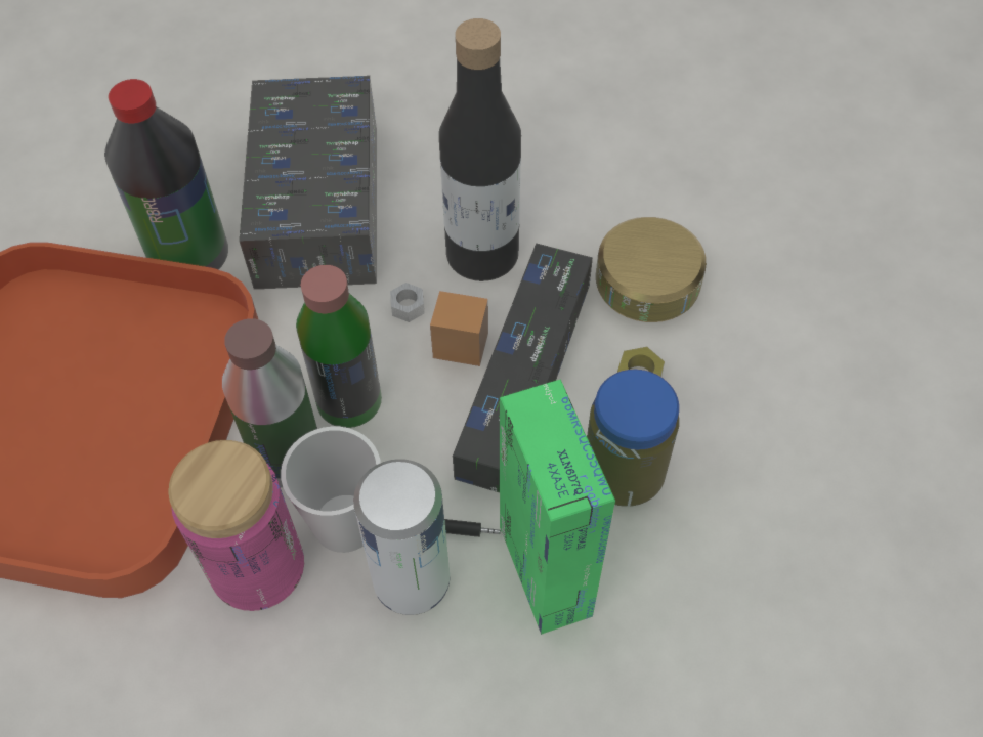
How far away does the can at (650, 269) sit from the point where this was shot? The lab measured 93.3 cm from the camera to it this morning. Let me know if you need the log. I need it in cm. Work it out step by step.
Depth: about 93.3 cm (your figure)
So the depth is 93.3 cm.
